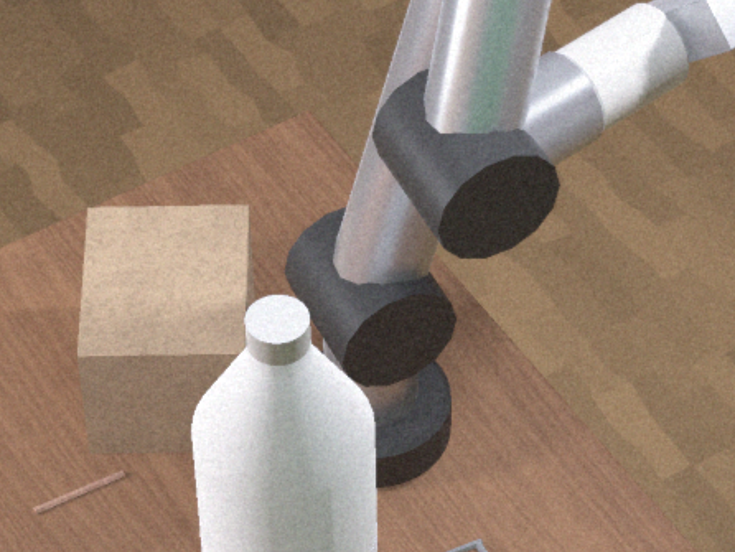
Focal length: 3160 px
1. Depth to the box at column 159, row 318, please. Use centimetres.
176 cm
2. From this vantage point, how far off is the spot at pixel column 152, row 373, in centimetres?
175 cm
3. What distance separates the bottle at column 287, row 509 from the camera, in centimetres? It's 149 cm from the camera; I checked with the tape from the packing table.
149 cm
